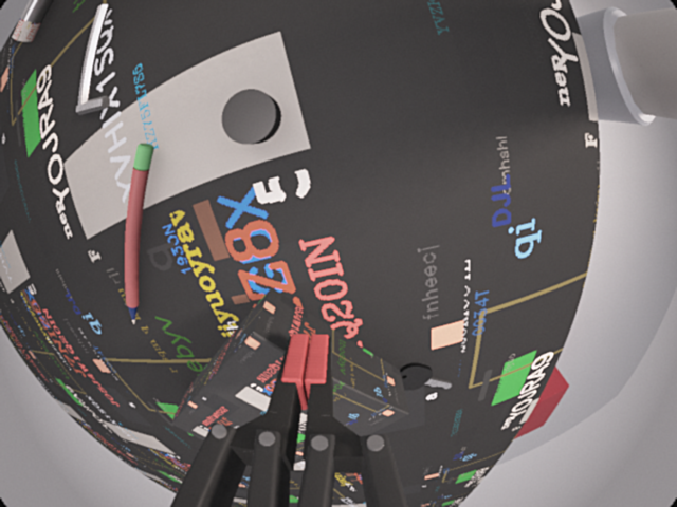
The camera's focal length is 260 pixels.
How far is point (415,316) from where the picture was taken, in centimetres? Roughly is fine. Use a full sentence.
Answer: The camera is separated from point (415,316) by 15 centimeters.
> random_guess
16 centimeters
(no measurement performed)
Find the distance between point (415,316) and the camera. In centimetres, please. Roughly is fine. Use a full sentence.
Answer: The range from the camera to point (415,316) is 15 centimeters.
